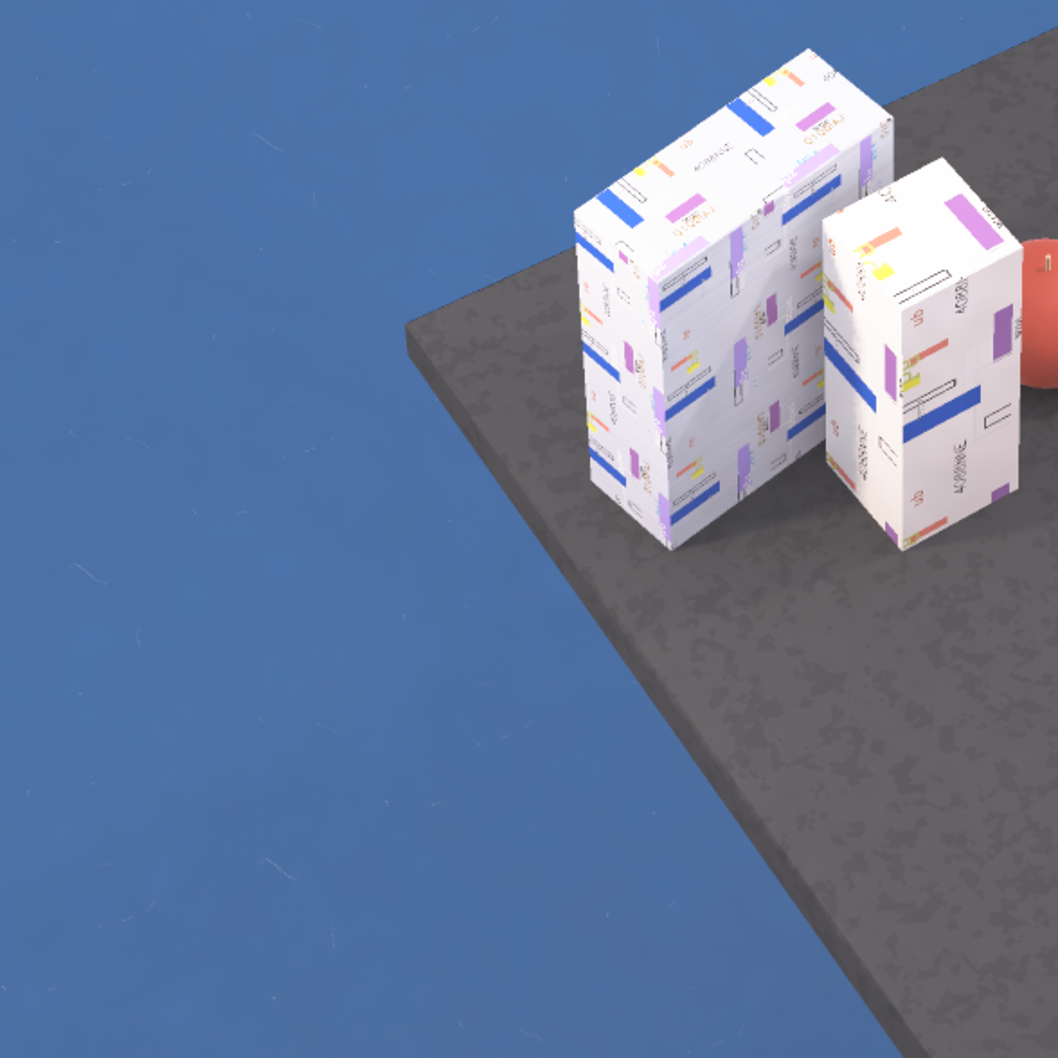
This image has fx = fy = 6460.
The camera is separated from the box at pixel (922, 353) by 3.12 metres.
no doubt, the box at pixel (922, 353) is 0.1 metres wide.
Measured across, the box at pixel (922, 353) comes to 0.1 metres.
